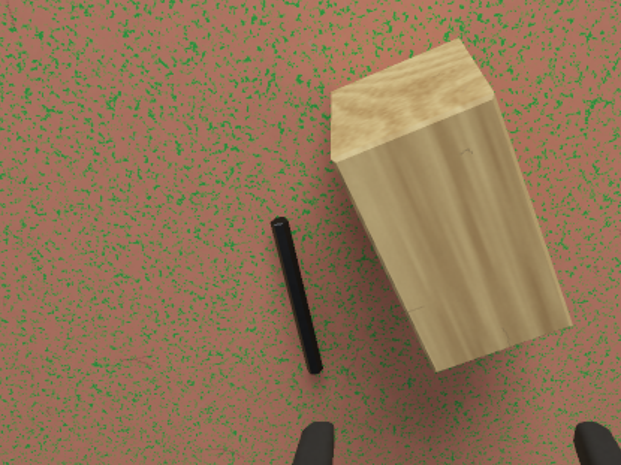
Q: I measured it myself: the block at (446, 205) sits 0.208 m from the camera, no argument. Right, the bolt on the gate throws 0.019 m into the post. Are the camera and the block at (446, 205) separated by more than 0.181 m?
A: yes
